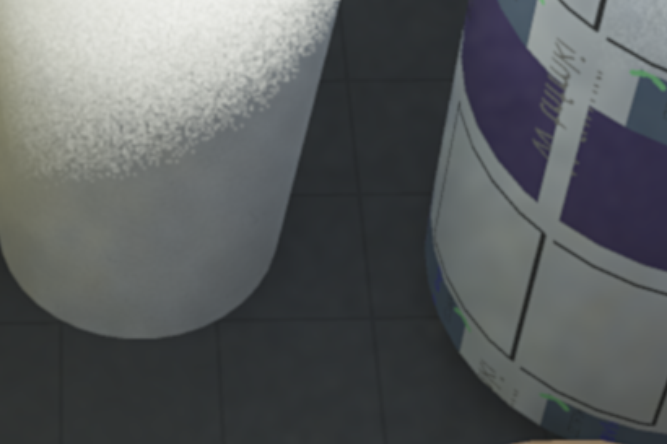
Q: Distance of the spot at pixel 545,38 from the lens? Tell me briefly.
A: The camera is separated from the spot at pixel 545,38 by 29.1 cm.
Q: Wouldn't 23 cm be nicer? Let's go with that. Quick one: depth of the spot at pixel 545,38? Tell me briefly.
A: The camera sees the spot at pixel 545,38 at a depth of 29.1 cm.
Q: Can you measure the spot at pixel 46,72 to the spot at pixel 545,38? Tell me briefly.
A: The distance from the spot at pixel 46,72 to the spot at pixel 545,38 is 6.7 cm.
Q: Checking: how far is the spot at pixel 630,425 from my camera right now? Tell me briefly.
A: Measured from the camera, the spot at pixel 630,425 is 33.8 cm away.
